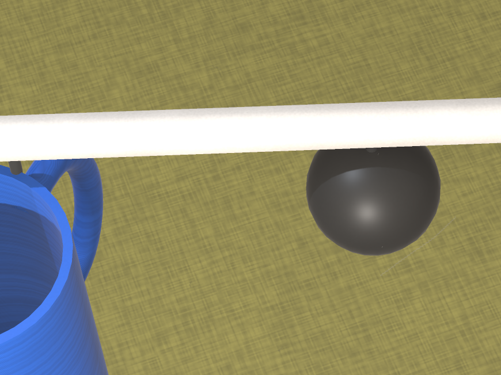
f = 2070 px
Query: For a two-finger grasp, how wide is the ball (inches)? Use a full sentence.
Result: The width of the ball is 1.6 inches.
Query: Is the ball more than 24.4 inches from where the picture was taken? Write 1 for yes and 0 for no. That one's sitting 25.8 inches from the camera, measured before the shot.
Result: 1.
